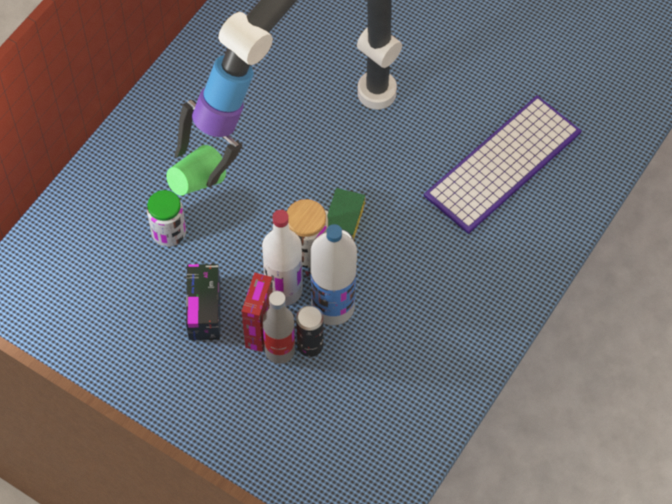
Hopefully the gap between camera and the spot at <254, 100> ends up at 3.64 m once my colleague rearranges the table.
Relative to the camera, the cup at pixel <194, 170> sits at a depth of 2.98 m.
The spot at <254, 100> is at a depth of 3.46 m.
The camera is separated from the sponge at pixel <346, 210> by 3.28 m.
